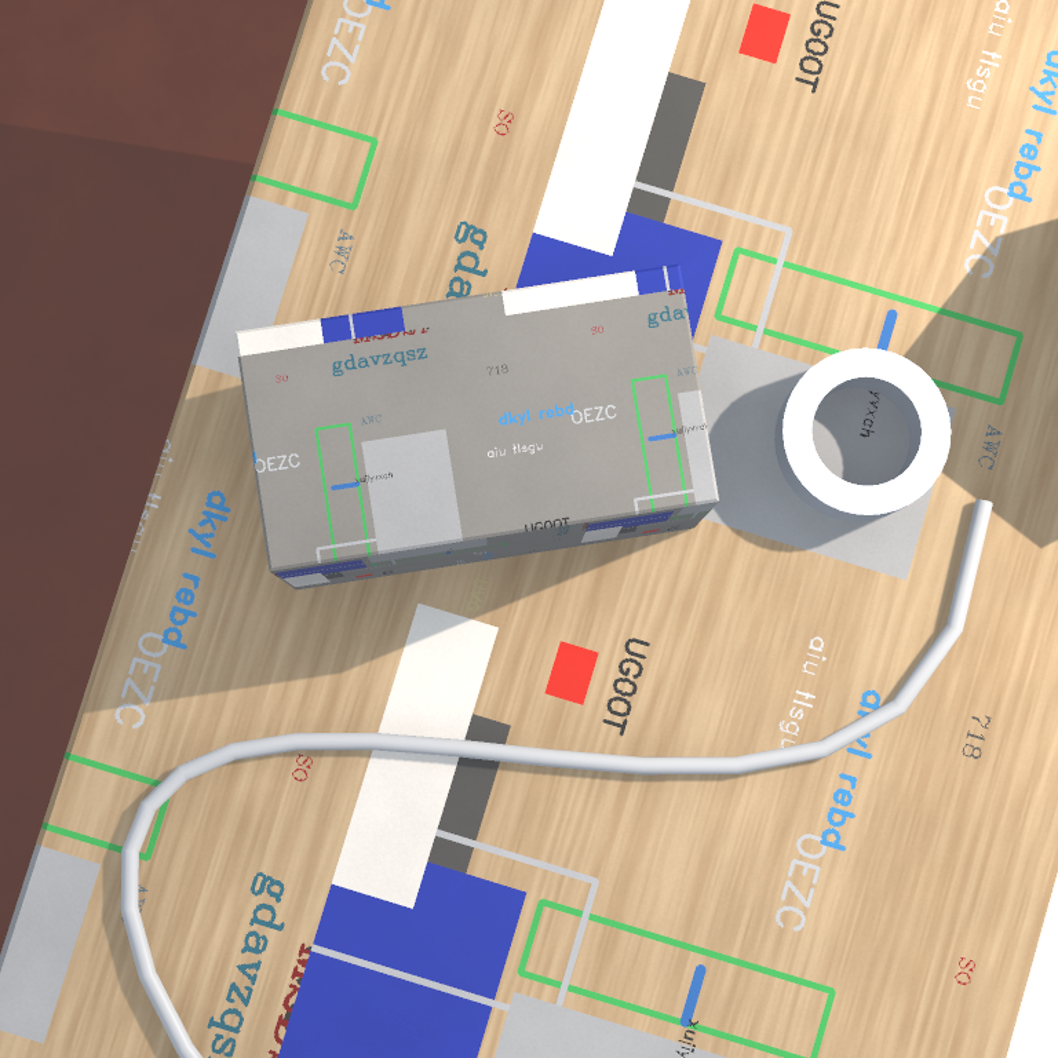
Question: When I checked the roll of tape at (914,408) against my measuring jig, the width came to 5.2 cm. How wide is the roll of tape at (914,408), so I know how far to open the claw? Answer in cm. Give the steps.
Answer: True size ≈ 5.2 cm, as given
There's nothing to calculate: the width is 5.2 cm.
